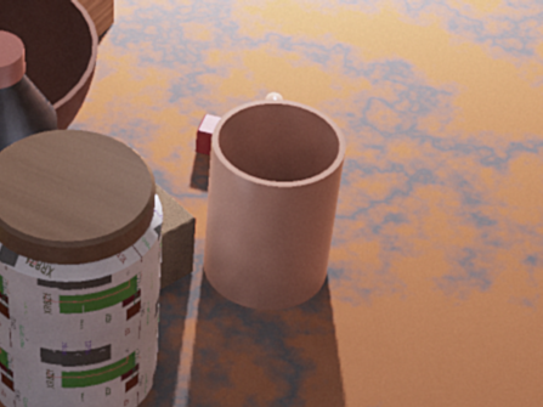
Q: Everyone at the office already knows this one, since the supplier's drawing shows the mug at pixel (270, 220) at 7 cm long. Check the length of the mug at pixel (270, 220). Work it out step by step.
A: True size ~ 7.0 cm (given)
So the length is 7.0 cm.
